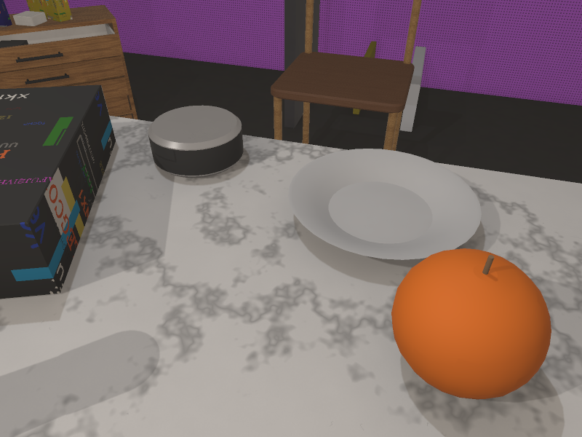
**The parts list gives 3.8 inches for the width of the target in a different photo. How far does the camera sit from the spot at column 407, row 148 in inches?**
81.7 inches

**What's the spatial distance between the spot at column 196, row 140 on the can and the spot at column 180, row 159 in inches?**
0.9 inches

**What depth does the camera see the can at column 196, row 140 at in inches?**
15 inches

